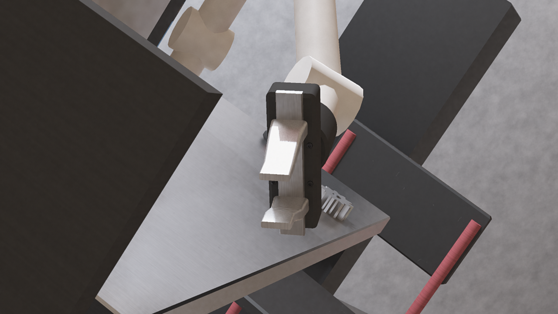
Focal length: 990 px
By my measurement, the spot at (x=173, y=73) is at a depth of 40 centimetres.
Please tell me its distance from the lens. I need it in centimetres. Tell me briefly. 40 cm from the camera.
